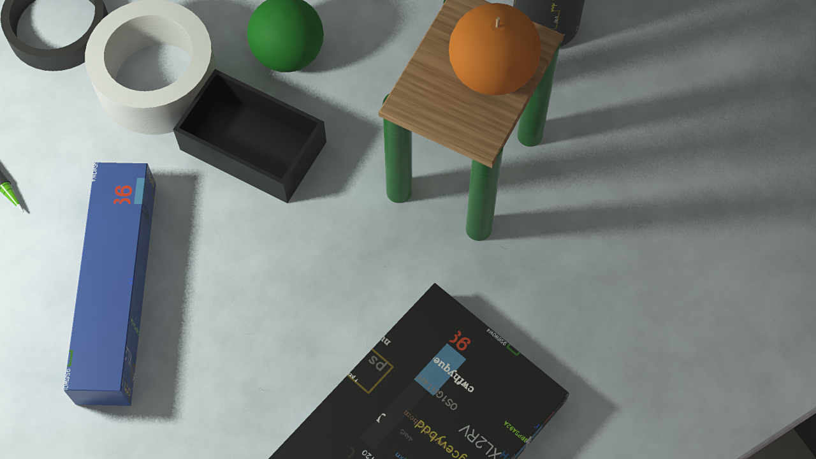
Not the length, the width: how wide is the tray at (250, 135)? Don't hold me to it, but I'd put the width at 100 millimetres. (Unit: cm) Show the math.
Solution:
Distance ≈ 112.0 cm
Opposite edges: (230, 174), (269, 96)
Apparent span = sqrt((269 - 230)^2 + (174 - 96)^2) = 87 px
Focal length ≈ 1310 px
Physical span = distance * apparent span / focal length = 112.0 * 87 / 1310 = 7.4 cm
